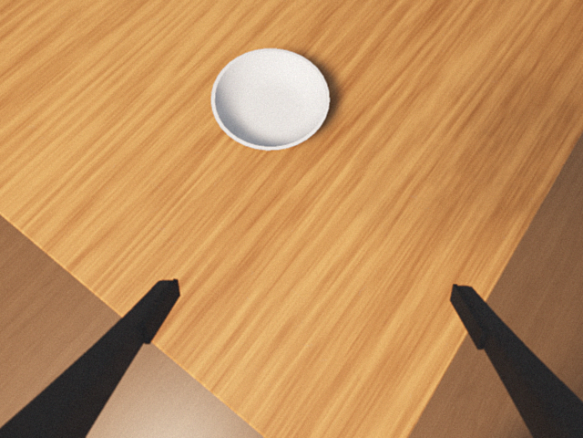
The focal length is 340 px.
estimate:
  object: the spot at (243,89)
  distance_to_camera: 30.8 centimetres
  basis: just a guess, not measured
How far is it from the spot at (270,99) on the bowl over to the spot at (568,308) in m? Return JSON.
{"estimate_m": 1.031}

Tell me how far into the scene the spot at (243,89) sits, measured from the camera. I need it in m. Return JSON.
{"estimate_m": 0.346}

